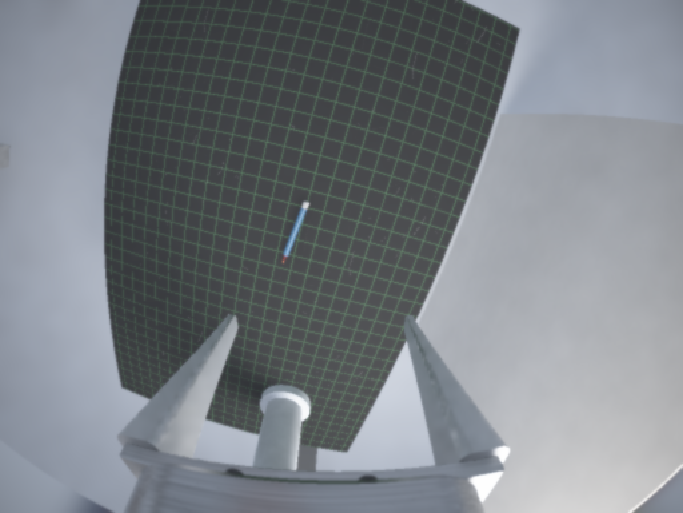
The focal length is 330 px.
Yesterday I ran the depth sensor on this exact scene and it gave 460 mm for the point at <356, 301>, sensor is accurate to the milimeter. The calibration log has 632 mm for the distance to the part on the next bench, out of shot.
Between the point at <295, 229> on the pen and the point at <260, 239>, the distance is 52 mm.
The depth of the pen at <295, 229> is 412 mm.
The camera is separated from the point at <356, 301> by 460 mm.
